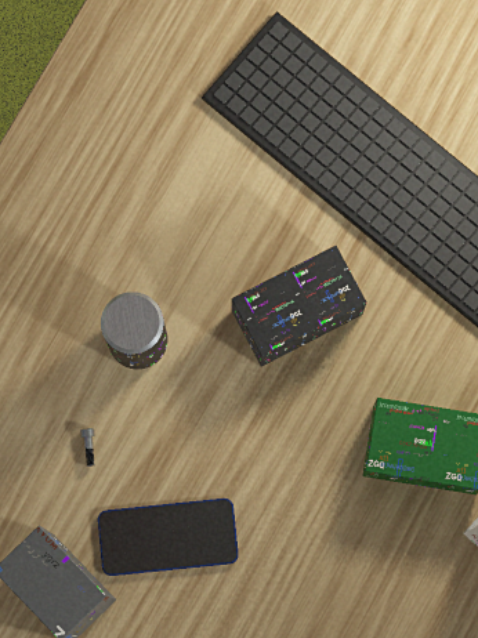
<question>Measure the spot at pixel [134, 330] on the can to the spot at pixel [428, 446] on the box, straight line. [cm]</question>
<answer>34 cm</answer>
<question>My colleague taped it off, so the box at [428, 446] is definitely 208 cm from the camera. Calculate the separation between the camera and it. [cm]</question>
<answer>208 cm</answer>
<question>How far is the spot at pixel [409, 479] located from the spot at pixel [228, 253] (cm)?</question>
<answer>33 cm</answer>
